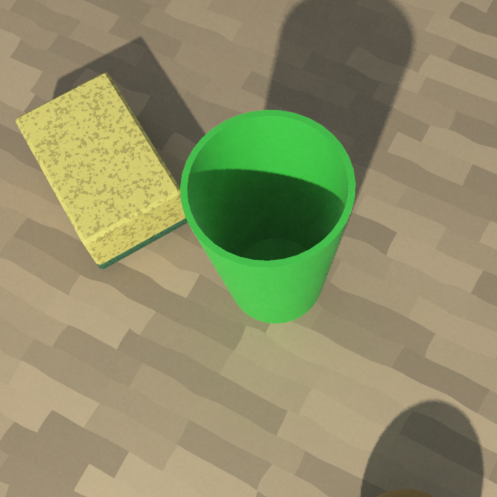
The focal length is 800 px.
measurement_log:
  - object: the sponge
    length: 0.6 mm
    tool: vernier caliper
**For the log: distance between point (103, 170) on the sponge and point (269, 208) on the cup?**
I'd say 93 mm.

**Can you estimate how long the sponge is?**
0.6 mm can't be right. It looks like about 97 mm.

